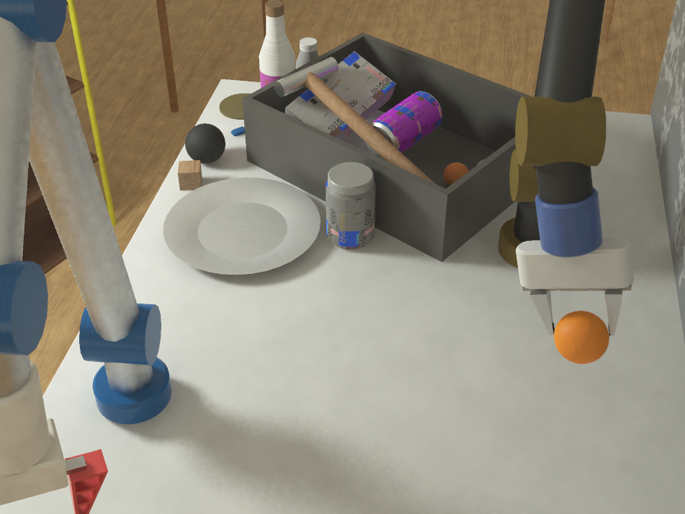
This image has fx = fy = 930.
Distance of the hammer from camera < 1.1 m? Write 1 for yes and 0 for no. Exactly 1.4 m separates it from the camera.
0
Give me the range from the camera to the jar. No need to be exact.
1.3 m.
